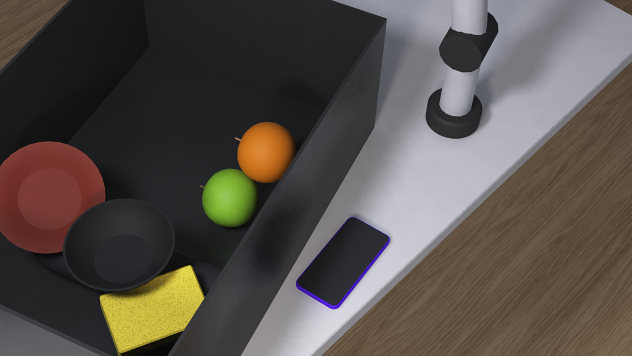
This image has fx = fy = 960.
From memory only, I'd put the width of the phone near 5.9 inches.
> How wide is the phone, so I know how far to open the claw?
roughly 2.7 inches
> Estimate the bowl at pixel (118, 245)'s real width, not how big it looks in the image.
roughly 5.1 inches
